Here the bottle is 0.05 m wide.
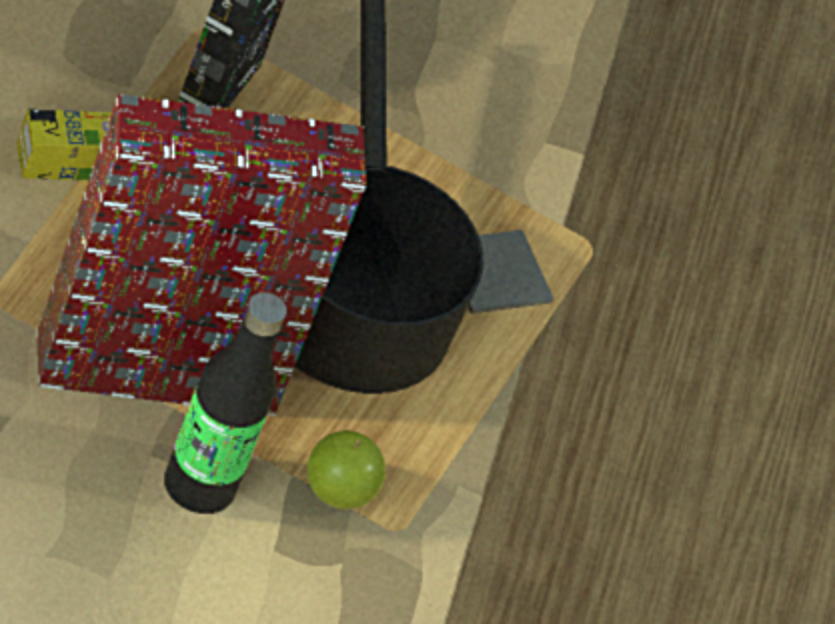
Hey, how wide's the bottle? It's 0.05 m, as stated.
